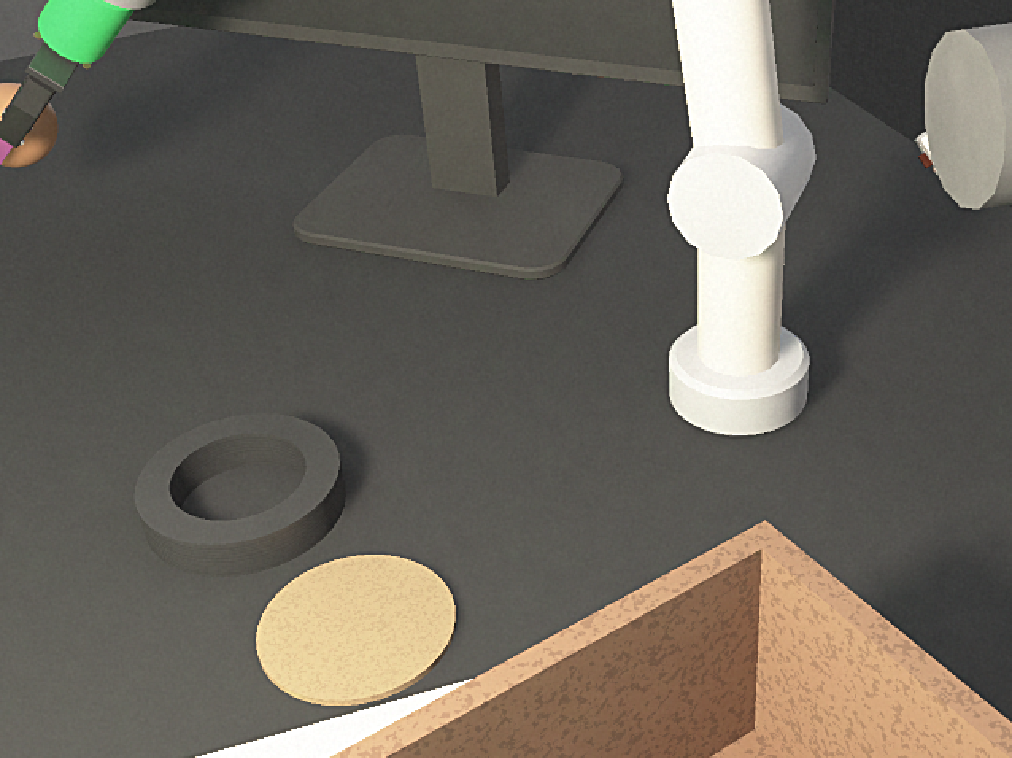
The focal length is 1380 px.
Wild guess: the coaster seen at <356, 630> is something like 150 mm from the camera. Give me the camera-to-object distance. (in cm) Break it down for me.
Physical size ≈ 10.0 cm
Edges: (261, 661), (451, 598)
Apparent size = √((451 − 261)² + (661 − 598)²) = 200 px
Distance from the camera = focal length × physical size ÷ apparent size = 1380 × 10.0 ÷ 200 = 69.0 cm
